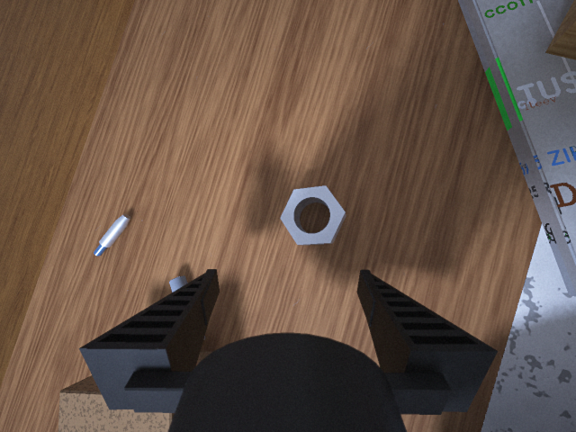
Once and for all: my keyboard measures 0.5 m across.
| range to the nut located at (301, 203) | 0.15 m. |
